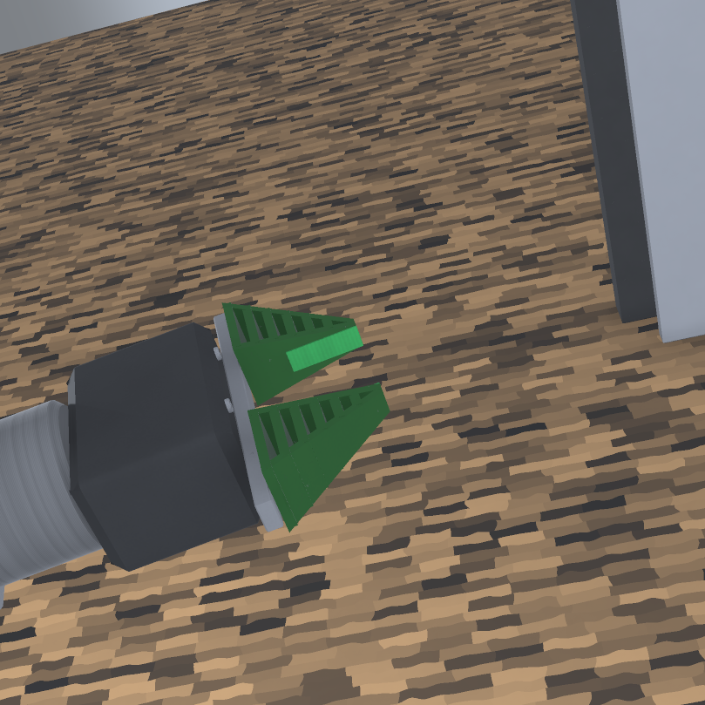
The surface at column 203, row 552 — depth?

Around 2.07m.

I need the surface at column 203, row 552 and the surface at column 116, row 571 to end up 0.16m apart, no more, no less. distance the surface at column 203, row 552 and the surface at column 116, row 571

Straight line: 0.15m.

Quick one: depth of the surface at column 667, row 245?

I'd estimate 2.13m.

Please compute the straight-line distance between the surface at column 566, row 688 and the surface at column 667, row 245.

approx 0.83m

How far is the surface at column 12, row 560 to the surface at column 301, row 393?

roughly 1.97m

